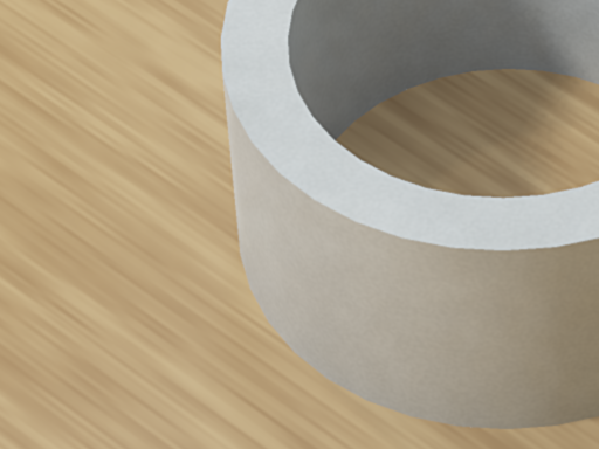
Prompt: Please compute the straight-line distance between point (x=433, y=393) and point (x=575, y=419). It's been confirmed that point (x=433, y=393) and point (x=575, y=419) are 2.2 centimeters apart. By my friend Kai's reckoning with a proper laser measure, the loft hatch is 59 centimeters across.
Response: 2.2 centimeters, as you mentioned.

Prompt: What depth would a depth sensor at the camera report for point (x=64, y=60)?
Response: Depth: 62.3 centimeters.

